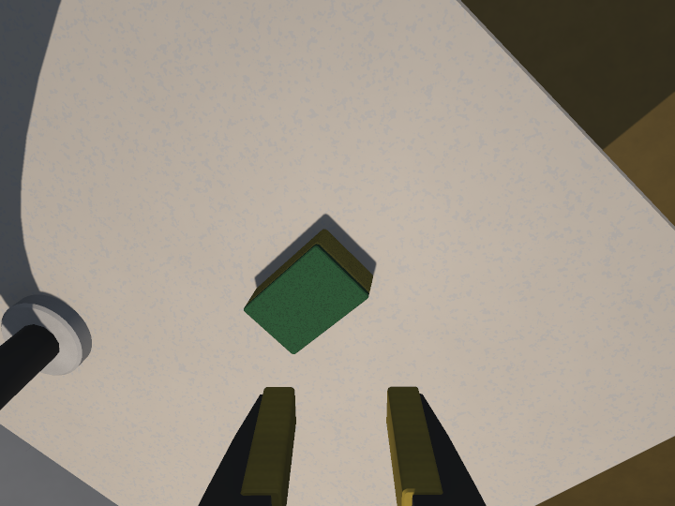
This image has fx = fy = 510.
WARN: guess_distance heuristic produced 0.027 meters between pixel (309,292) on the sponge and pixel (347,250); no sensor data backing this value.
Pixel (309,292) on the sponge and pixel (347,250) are 0.049 meters apart.
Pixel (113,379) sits 0.561 meters from the camera.
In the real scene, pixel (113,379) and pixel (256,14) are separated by 0.409 meters, point to point.
